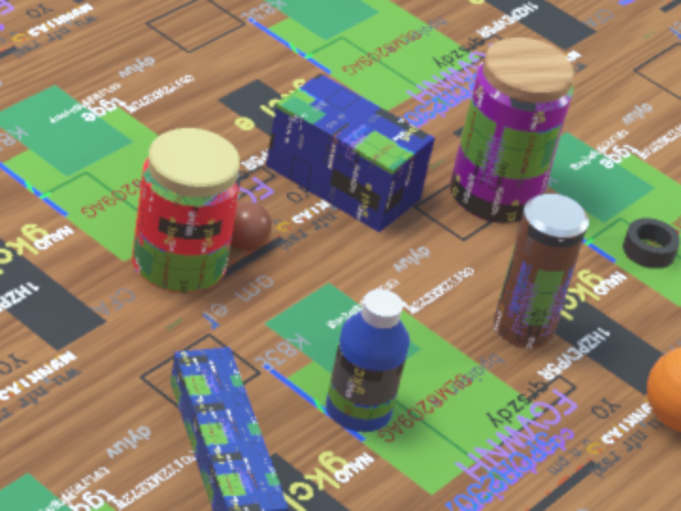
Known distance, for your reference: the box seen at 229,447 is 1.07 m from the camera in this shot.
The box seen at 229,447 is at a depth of 1.07 m.
